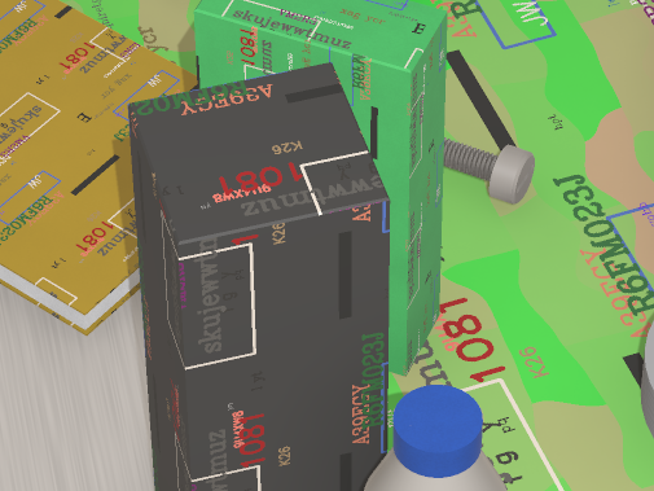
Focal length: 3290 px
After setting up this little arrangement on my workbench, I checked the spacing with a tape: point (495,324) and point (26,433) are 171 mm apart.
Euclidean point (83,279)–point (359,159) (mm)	240
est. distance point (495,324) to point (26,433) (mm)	171
